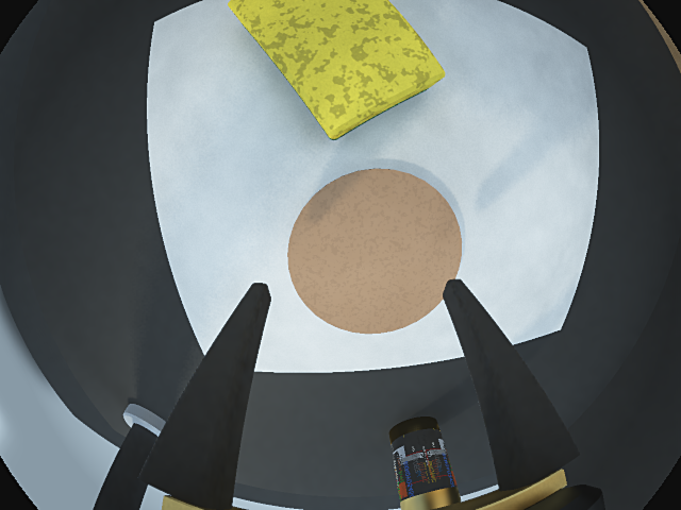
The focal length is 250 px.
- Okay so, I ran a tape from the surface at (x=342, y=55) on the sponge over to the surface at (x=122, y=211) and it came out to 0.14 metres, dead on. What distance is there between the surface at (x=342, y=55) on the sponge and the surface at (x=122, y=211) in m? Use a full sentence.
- The surface at (x=342, y=55) on the sponge and the surface at (x=122, y=211) are 0.14 metres apart.
